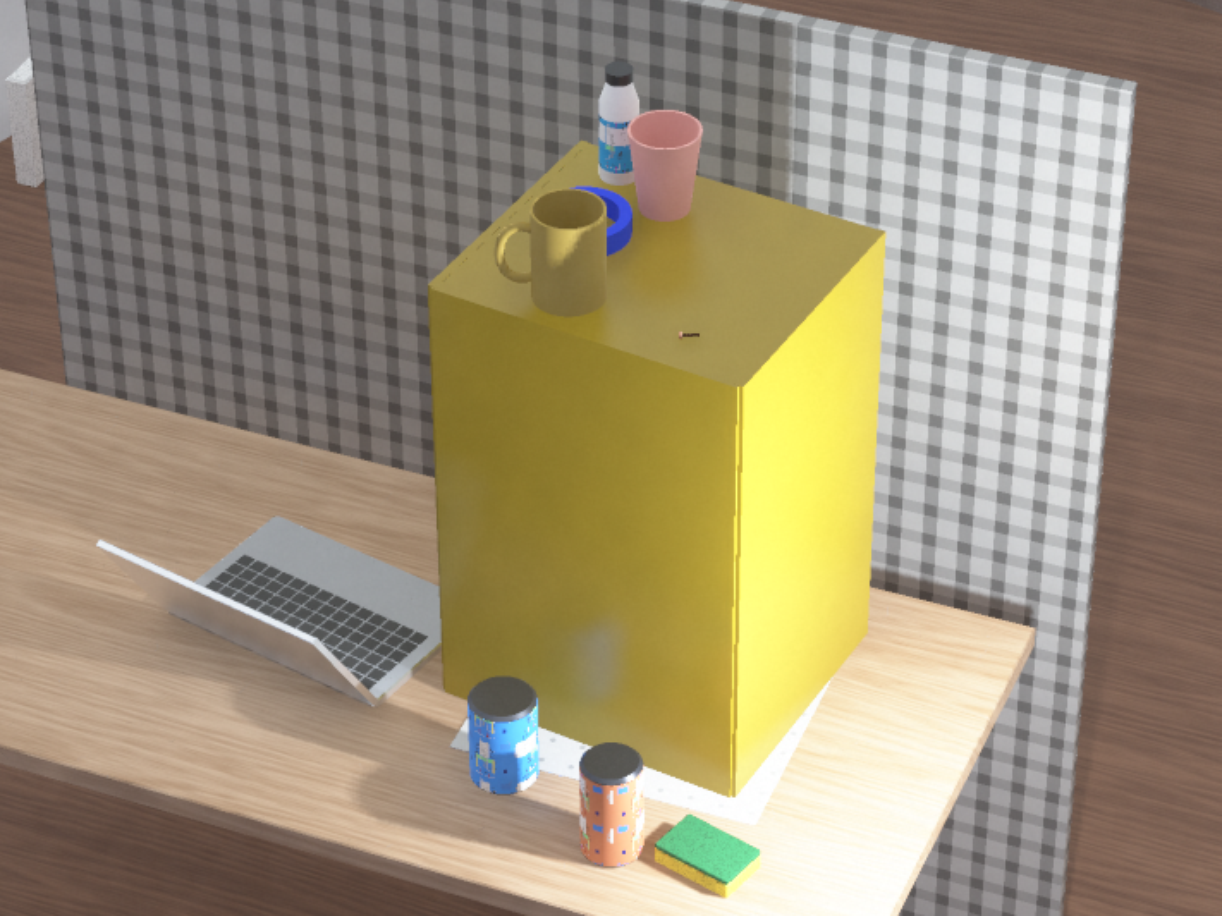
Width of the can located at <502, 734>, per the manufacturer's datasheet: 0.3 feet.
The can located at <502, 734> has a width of 0.3 feet.
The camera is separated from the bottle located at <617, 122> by 17.2 feet.
